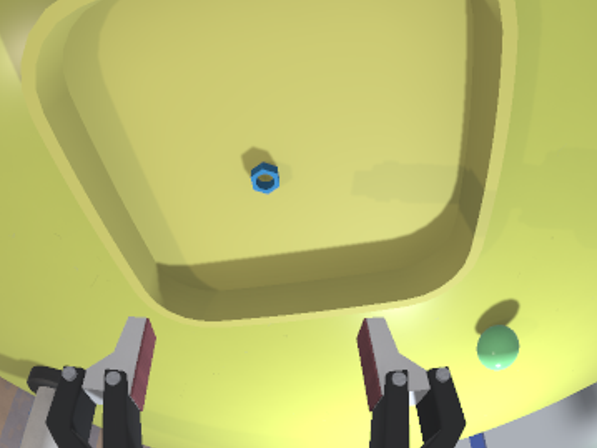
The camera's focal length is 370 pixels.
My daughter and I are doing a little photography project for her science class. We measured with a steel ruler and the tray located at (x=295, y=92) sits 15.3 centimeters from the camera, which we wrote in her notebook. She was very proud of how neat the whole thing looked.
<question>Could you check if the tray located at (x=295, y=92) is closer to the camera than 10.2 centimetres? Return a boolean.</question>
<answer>False</answer>
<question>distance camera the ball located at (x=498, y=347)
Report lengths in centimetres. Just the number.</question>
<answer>26.7</answer>
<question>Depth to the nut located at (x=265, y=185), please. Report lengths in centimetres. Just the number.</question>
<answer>18</answer>
